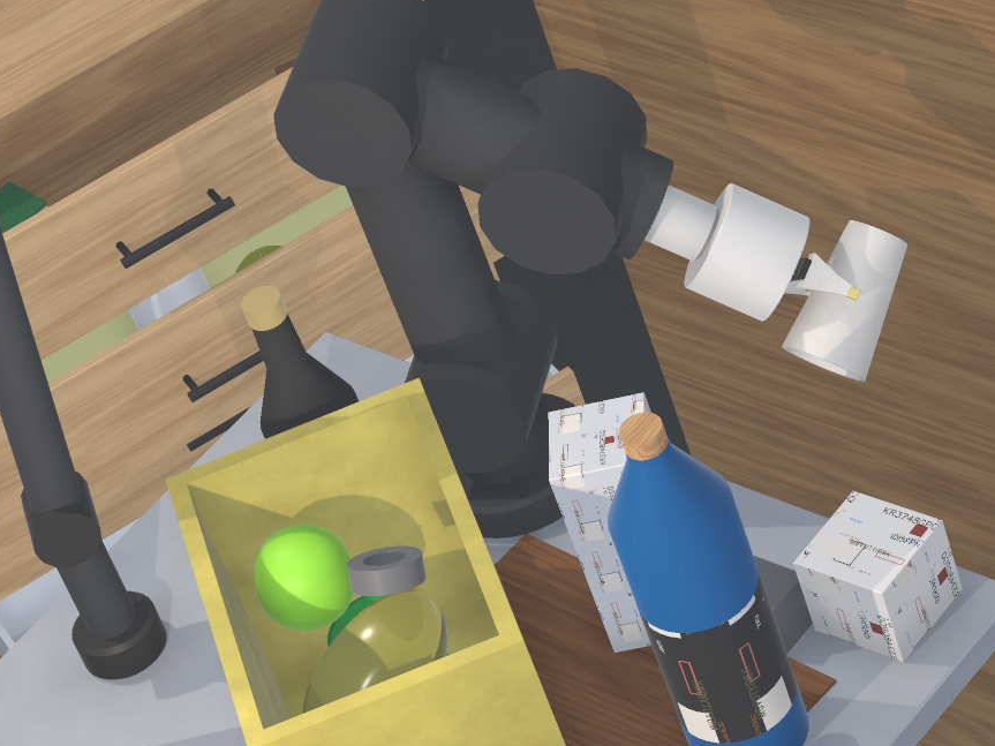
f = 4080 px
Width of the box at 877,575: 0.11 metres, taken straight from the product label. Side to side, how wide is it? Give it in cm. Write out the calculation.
Actual span = 11.0 cm (your figure)
Answer: 11.0 cm
